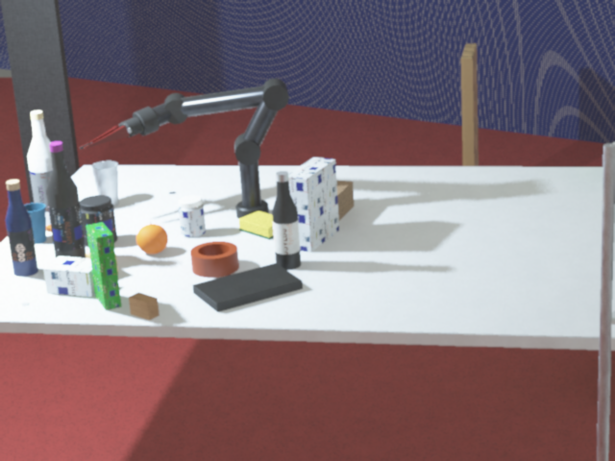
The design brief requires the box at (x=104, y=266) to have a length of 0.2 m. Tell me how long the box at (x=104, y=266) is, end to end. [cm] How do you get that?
Depth ≈ 294.4 cm
Edges: (98, 223), (109, 309)
Span in pixels = sqrt((109 - 98)^2 + (309 - 223)^2) = 87 px
Focal length ≈ 1320 px
Actual span = depth * span in pixels / focal length = 294.4 * 87 / 1320 = 19.4 cm
